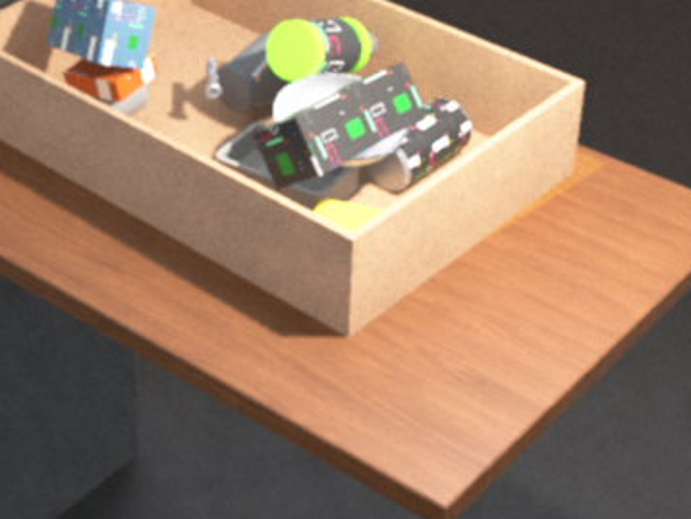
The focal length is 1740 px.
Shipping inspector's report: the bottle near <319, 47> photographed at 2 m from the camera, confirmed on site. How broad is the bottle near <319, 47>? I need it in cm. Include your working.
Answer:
Distance from the camera ≈ 200.0 cm (given)
Endpoints: (319, 20), (324, 72)
Size in pixels = √((324 - 319)² + (72 - 20)²) = 52 px
True size = distance from the camera × size in pixels / focal length = 200.0 × 52 / 1740 = 6.0 cm
